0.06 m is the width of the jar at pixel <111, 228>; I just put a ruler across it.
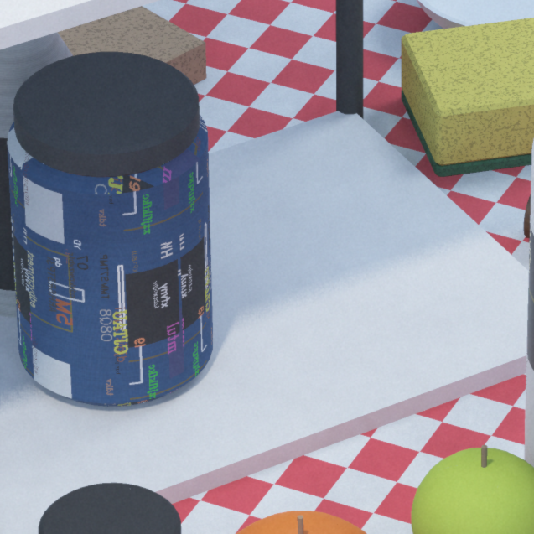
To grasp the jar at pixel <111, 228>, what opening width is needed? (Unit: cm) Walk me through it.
Real span = 6.0 cm (given)
No estimate is needed, so the answer is 6.0 cm.
